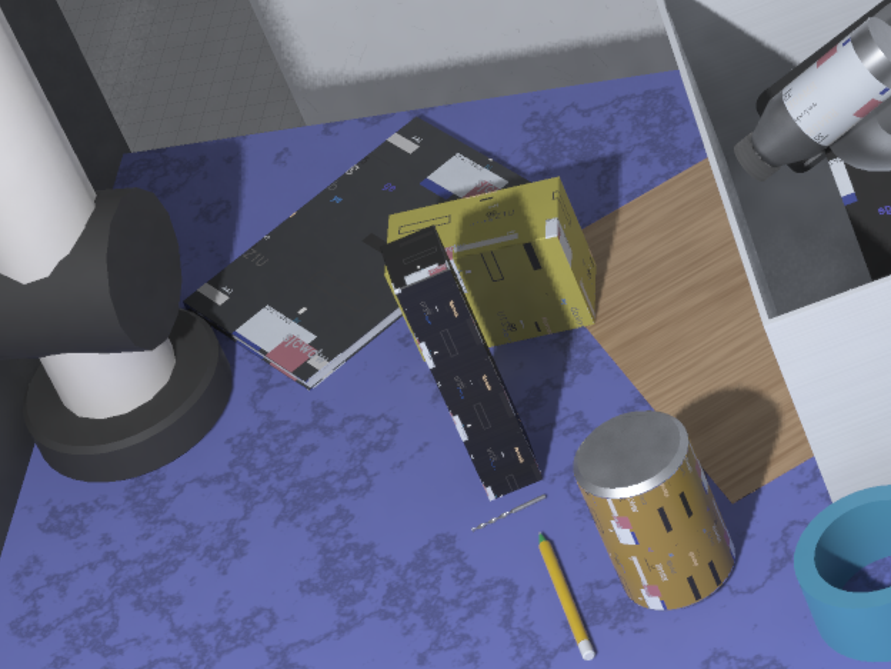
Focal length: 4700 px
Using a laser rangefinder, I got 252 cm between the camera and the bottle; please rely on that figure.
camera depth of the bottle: 252 cm
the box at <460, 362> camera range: 251 cm
